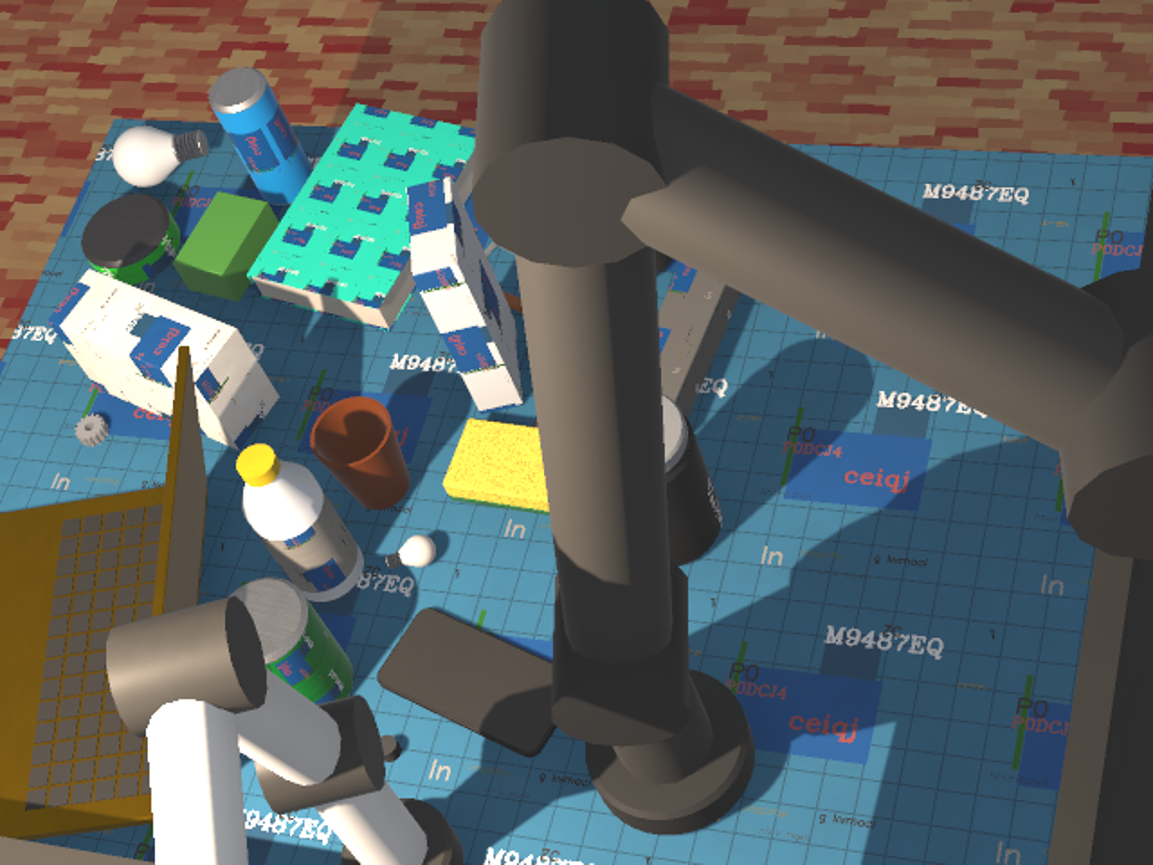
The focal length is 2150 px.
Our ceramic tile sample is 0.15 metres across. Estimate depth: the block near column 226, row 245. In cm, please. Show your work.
Physical span: about 6.1 cm
Edge pixels: (193, 229), (255, 258)
Apparent span = sqrt((255 - 193)^2 + (258 - 229)^2) = 68 px
Depth = focal length * physical span / apparent span = 2150 * 6.1 / 68 = 192.9 cm
